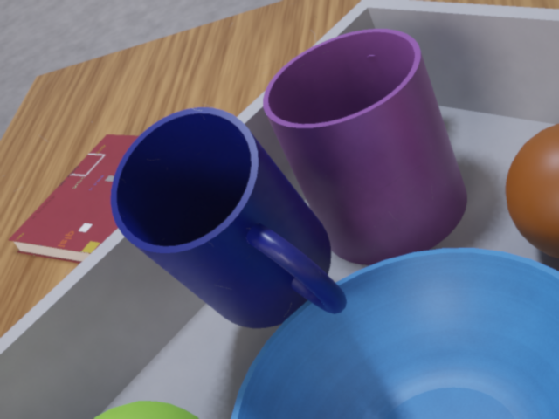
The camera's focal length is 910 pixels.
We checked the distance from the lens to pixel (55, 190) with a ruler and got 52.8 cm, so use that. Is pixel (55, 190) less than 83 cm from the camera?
Yep

